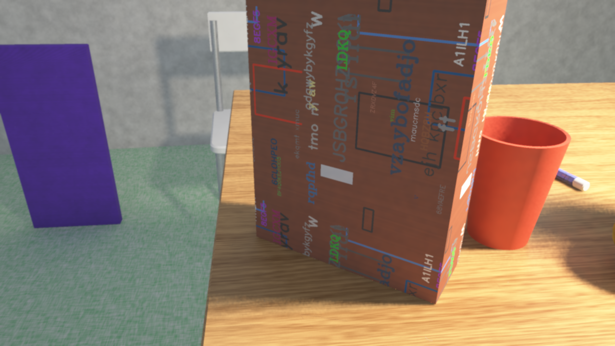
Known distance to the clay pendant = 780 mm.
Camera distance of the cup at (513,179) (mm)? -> Depth: 350 mm.
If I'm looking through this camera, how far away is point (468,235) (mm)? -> Approximately 405 mm.
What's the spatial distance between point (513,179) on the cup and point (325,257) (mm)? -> Roughly 156 mm.
